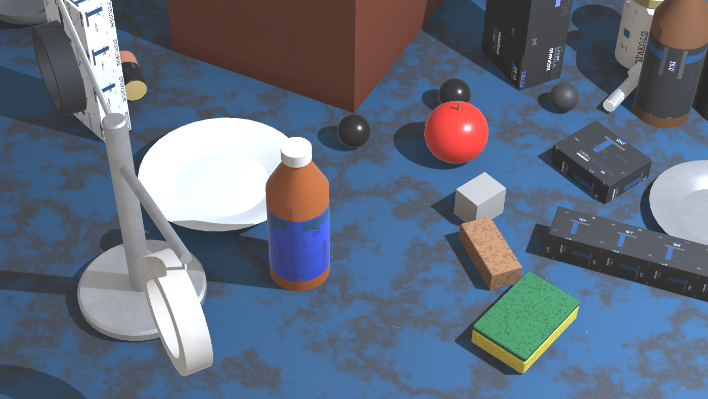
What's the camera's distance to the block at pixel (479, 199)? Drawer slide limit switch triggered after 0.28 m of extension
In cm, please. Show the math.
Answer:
Actual size ≈ 6.1 cm
Endpoints: (455, 214), (503, 186)
Apparent size = √((503 - 455)² + (214 - 186)²) = 56 px
Focal length ≈ 1210 px
Distance = focal length · actual size / apparent size = 1210 · 6.1 / 56 = 131.8 cm
